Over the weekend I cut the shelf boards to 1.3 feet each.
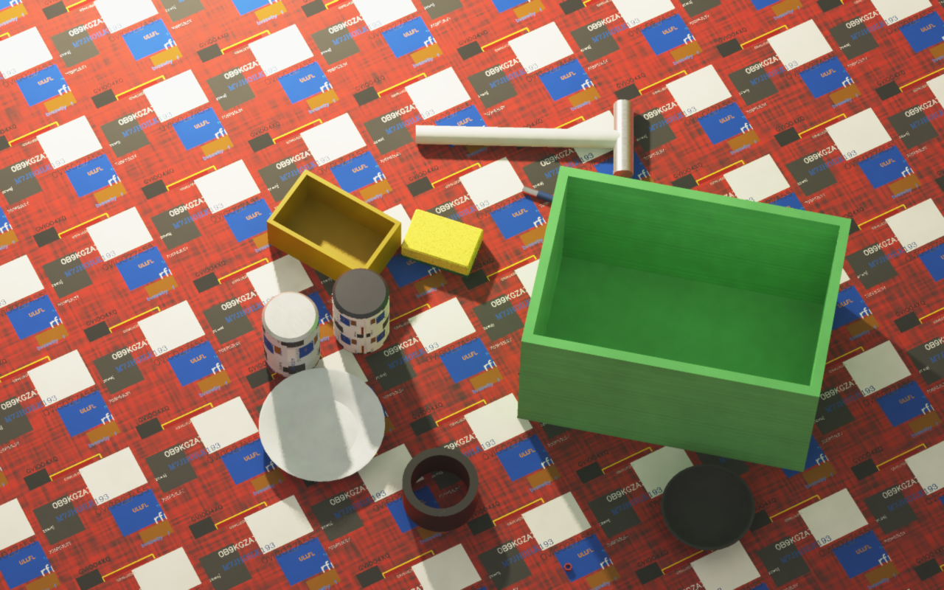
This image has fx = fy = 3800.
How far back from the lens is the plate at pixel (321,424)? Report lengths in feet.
roughly 16 feet
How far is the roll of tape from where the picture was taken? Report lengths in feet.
roughly 16 feet
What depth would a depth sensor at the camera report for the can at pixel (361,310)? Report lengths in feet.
roughly 16 feet
